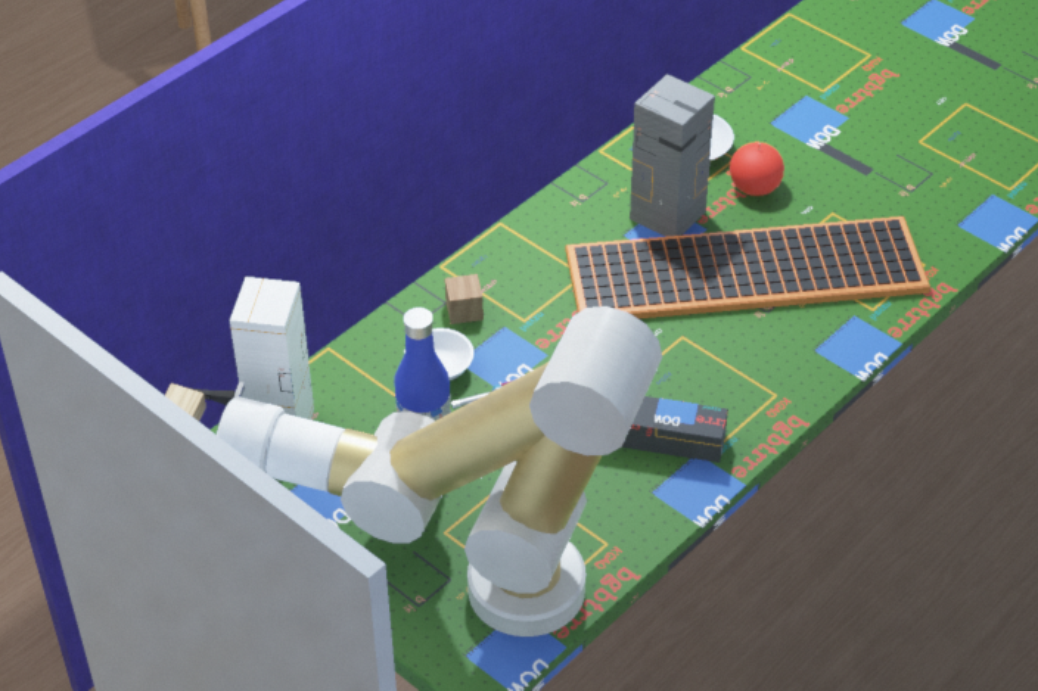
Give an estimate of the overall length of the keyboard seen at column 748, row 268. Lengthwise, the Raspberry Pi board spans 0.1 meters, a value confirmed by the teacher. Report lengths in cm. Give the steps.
Distance from the camera ≈ 250.3 cm
Endpoints: (572, 284), (917, 255)
Span in the image = √((917 - 572)² + (284 - 255)²) = 346 px
Focal length ≈ 2020 px
Physical span = distance from the camera × span in the image / focal length = 250.3 × 346 / 2020 = 42.9 cm
